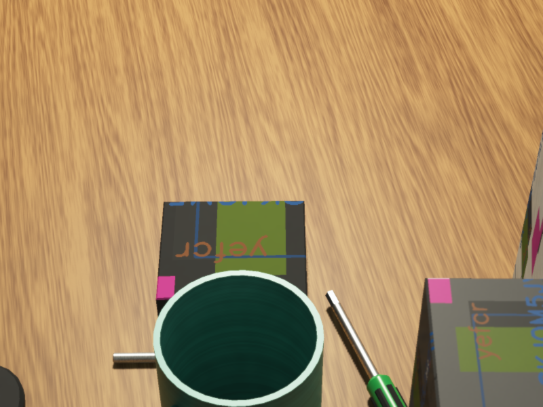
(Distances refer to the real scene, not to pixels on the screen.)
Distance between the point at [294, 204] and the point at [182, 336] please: 6.2 inches.
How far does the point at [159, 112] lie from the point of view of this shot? 32.6 inches.
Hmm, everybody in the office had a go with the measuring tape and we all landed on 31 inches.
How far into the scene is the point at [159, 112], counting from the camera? 31 inches.
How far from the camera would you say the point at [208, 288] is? 22.1 inches.
